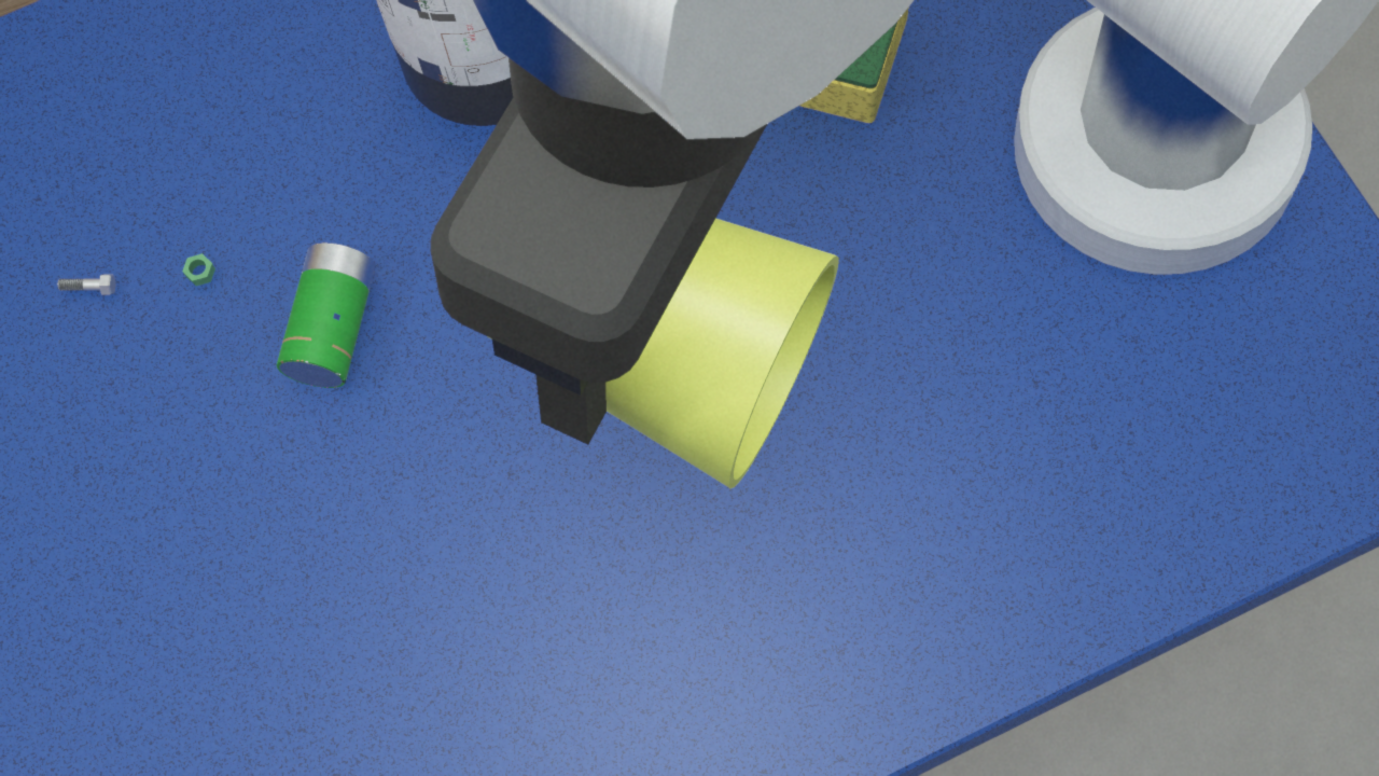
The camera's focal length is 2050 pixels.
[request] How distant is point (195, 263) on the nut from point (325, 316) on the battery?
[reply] 9 cm.
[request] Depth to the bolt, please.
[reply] 99.7 cm.
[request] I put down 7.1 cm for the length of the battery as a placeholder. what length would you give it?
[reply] 6.7 cm.
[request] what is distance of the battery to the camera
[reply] 95.7 cm.
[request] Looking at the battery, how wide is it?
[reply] 3.2 cm.
